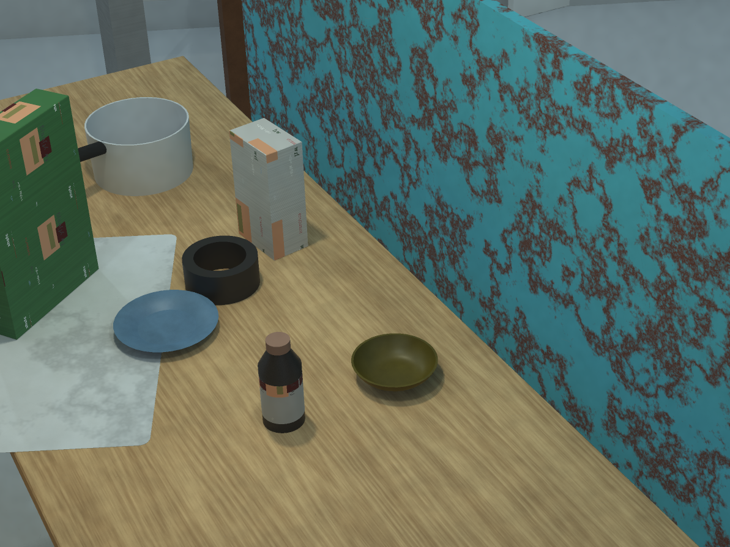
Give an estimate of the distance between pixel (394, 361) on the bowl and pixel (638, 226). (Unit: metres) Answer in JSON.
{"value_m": 0.37}

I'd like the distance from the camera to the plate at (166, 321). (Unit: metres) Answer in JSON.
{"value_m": 1.76}

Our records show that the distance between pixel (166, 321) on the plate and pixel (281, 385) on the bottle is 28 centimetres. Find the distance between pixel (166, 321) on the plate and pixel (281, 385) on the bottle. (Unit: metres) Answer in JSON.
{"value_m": 0.28}

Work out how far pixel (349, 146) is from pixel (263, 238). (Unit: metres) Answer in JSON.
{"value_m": 0.4}

